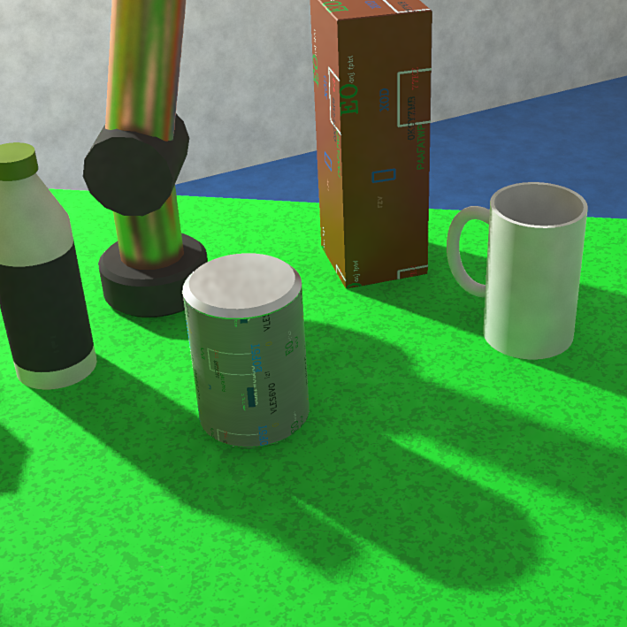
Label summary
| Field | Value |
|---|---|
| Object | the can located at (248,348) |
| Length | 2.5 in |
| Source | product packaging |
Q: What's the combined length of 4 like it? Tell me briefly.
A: Going by the figure you gave, it's 10 in.
